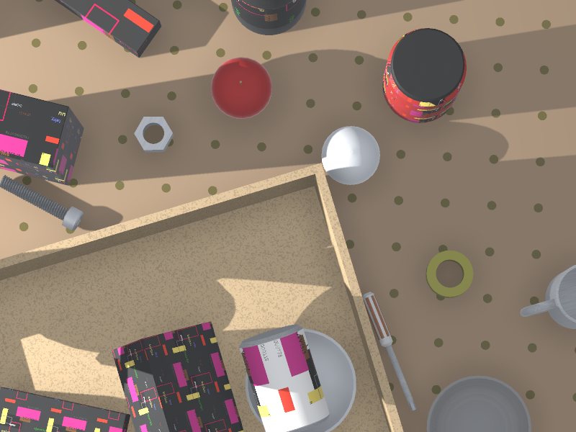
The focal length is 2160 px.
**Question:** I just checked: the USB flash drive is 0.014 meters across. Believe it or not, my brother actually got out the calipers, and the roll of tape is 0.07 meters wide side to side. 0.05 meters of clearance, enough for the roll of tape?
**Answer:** no

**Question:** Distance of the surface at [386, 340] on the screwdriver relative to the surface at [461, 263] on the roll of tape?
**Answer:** I get 0.16 meters.

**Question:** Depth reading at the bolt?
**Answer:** 3.19 meters.

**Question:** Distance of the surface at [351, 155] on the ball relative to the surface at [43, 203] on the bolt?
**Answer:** It comes to 0.46 meters.

